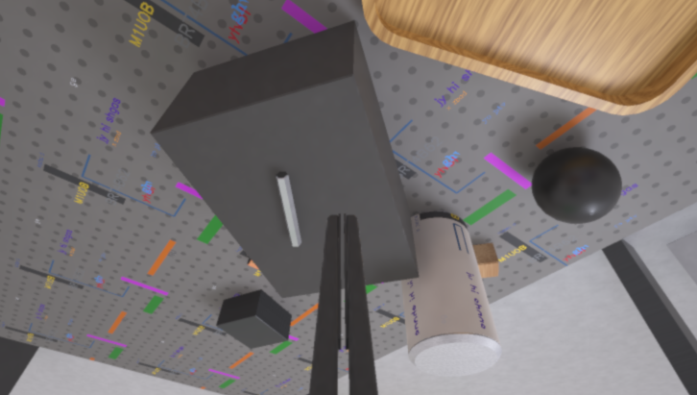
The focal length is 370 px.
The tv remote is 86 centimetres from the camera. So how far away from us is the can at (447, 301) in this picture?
27 centimetres
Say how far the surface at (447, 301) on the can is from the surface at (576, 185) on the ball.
11.8 centimetres
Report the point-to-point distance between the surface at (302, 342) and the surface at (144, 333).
22.5 centimetres
